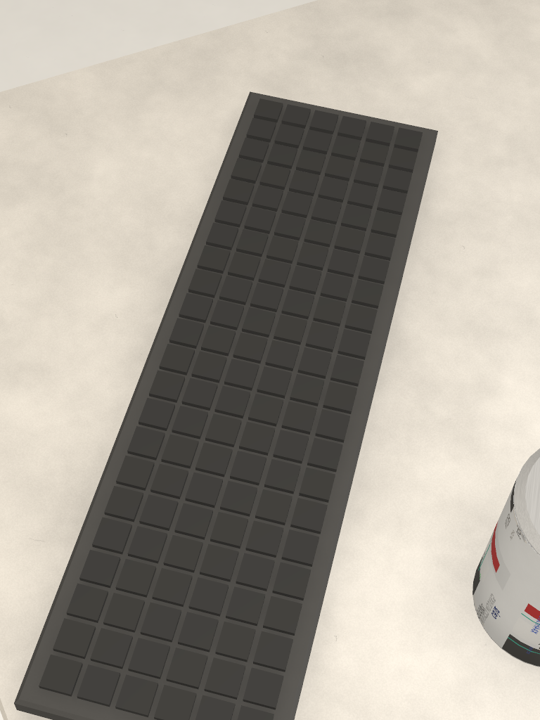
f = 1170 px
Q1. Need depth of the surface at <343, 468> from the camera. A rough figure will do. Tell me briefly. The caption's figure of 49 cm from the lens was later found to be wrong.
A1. 63 cm from the camera.

